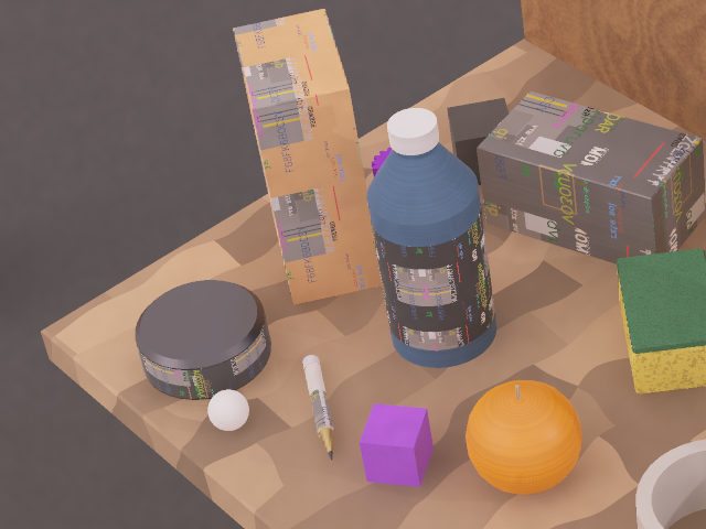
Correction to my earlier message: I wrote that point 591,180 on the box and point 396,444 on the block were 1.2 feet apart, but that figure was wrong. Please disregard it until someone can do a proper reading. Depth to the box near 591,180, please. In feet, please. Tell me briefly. The camera is 4.5 feet from the box near 591,180.
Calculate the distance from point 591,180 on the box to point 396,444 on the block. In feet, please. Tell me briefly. I get 0.8 feet.
